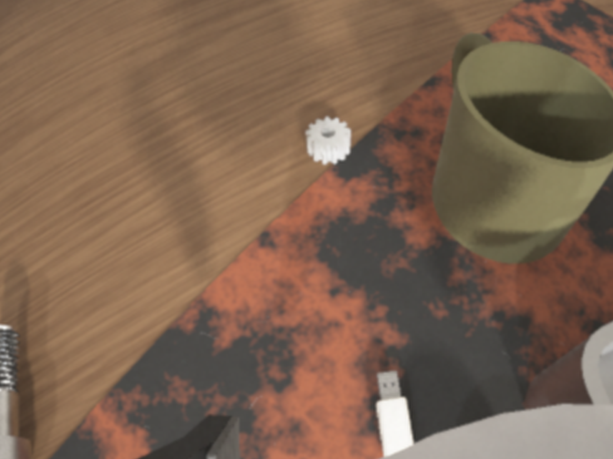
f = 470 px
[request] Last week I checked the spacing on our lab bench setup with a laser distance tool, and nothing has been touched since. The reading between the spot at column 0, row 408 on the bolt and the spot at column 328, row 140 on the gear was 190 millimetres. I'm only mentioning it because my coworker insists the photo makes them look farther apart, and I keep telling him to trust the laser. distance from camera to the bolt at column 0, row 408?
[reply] About 154 millimetres.
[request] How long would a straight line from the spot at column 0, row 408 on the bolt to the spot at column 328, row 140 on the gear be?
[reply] 190 millimetres.
